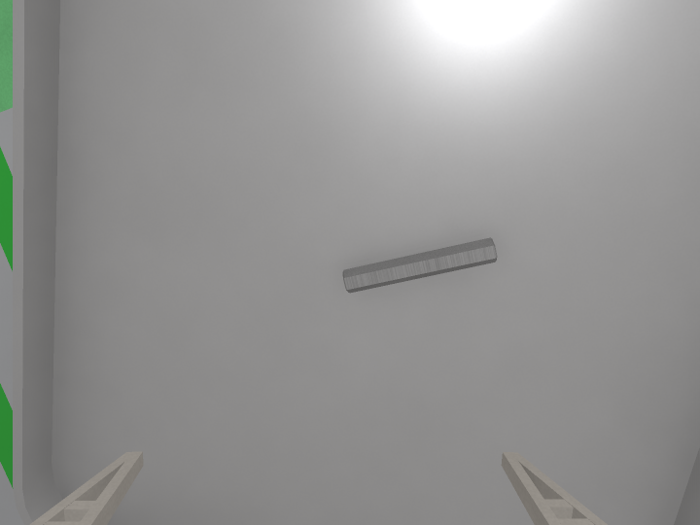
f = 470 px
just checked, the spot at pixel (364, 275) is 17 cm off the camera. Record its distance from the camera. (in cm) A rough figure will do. 17
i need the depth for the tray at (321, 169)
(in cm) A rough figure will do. 17
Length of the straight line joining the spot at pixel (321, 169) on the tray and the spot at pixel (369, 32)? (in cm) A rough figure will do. 5
